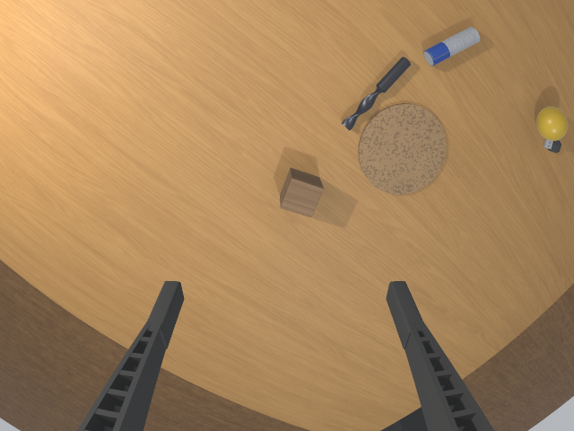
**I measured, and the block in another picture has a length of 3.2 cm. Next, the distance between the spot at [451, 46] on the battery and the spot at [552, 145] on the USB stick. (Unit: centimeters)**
20.8 centimetres

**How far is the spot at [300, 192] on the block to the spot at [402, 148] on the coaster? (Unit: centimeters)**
12.2 centimetres

